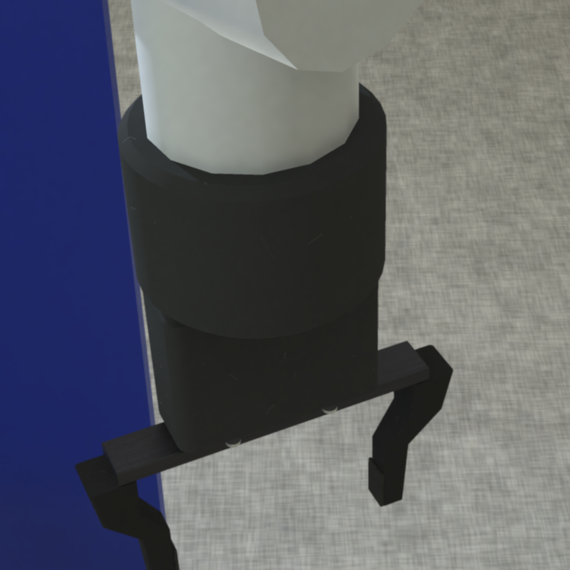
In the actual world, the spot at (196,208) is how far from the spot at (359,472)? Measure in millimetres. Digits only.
1740
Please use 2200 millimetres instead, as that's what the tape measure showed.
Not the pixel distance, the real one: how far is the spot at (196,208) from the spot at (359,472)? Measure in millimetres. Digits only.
2200
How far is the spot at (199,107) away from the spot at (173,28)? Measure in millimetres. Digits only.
27
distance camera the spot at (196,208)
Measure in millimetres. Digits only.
431
